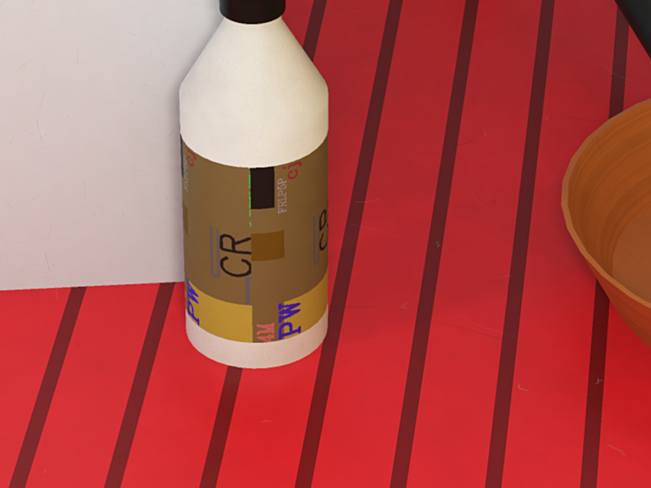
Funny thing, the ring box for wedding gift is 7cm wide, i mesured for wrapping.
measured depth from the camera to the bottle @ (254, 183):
143cm
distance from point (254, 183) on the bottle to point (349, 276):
14cm
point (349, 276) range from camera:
155cm
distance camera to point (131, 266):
154cm
